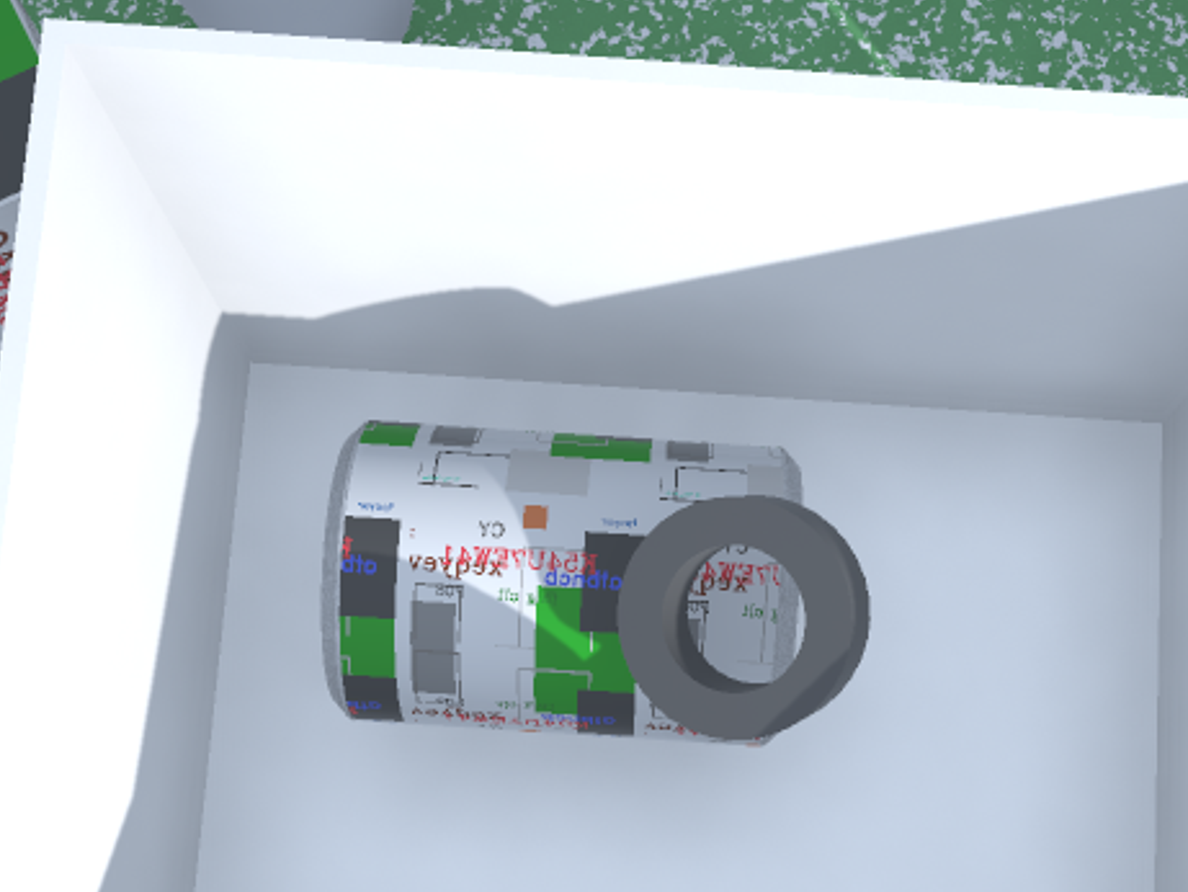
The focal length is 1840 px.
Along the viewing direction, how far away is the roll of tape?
15.9 inches
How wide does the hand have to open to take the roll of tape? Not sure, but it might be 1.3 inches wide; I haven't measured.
2.1 inches
